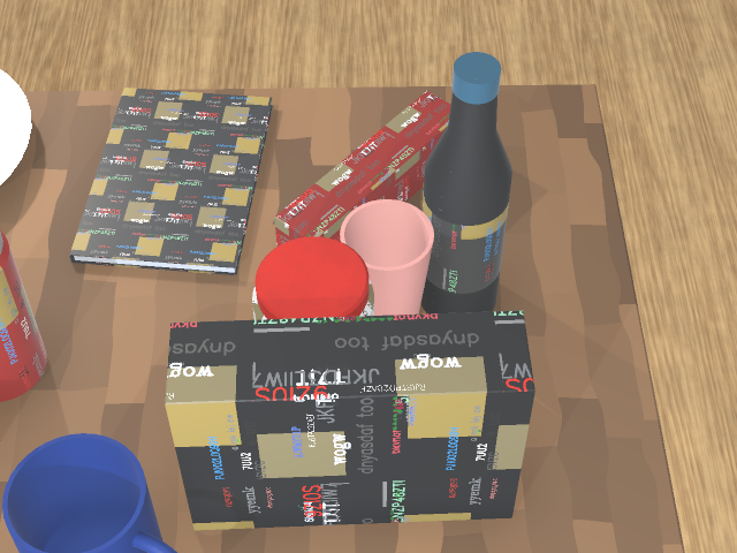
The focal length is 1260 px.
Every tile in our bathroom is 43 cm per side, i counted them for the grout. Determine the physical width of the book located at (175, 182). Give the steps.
Depth ~ 103.1 cm
Edges: (99, 164), (252, 197)
Size in the image = sqrt((252 - 99)**2 + (197 - 164)**2) = 157 px
True size = depth * size in the image / focal length = 103.1 * 157 / 1260 = 12.8 cm
